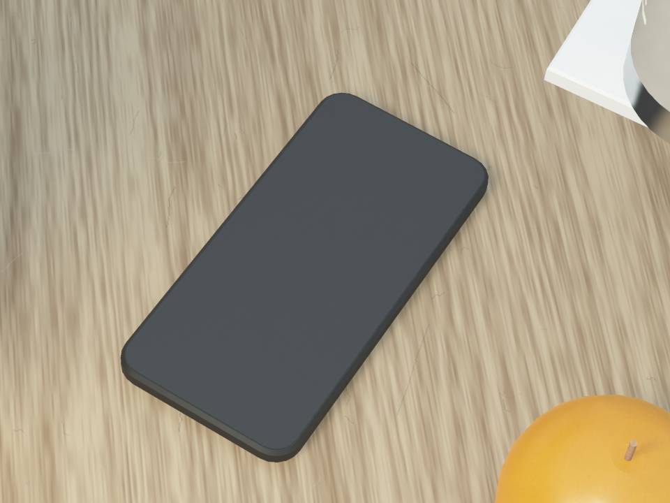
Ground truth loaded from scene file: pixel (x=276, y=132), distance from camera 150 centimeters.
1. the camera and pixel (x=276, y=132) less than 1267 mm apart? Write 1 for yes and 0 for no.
0
